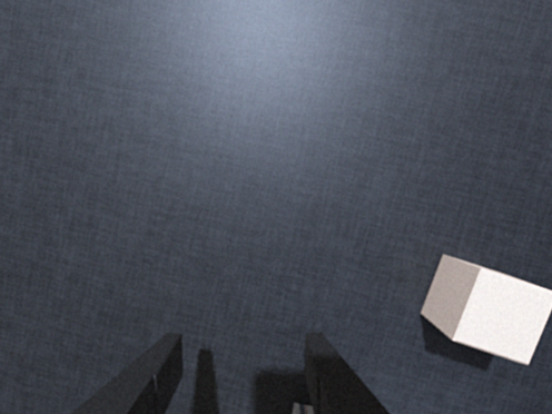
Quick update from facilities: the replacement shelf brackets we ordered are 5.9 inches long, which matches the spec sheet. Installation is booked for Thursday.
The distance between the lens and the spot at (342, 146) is 6.4 inches.
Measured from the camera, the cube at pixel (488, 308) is 5.2 inches away.
